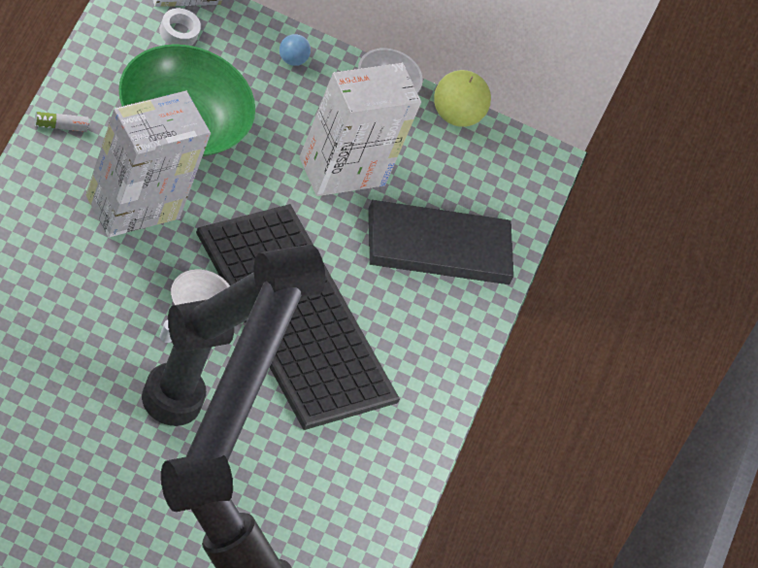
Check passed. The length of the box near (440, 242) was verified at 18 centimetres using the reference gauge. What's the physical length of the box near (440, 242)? 18 centimetres
